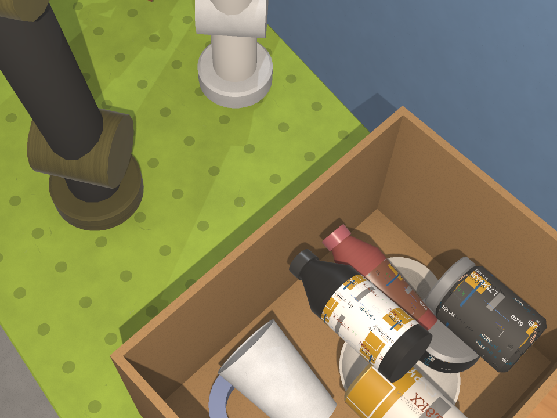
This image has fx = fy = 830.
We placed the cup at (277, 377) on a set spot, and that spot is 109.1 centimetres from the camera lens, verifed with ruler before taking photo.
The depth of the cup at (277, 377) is 109.1 centimetres.
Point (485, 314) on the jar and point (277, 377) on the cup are 28 centimetres apart.
